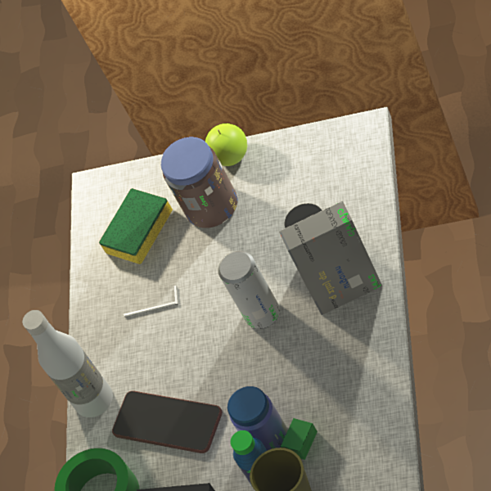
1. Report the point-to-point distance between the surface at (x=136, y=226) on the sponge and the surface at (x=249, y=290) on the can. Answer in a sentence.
As the crow flies, the surface at (x=136, y=226) on the sponge to the surface at (x=249, y=290) on the can is 0.29 m.
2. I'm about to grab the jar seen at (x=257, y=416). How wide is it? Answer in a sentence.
In reality, the jar seen at (x=257, y=416) is 0.06 m wide.
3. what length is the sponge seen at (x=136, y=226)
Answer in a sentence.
The overall length of the sponge seen at (x=136, y=226) works out to 0.11 m.
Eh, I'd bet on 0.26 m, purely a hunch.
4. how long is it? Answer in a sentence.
The span of the sponge seen at (x=136, y=226) along its longest direction is 0.11 m.
